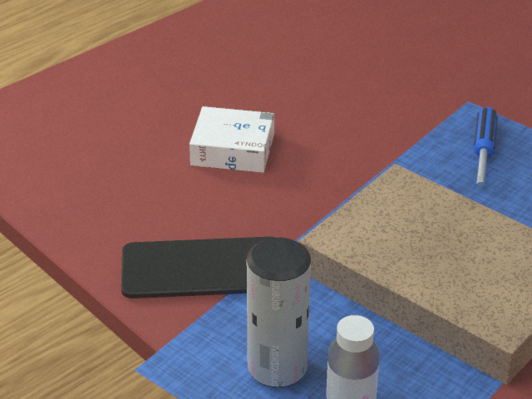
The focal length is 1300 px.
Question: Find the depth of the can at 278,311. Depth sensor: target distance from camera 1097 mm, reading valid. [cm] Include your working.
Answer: Distance from the camera = 109.7 cm (from the question)
Answer: 109.7 cm
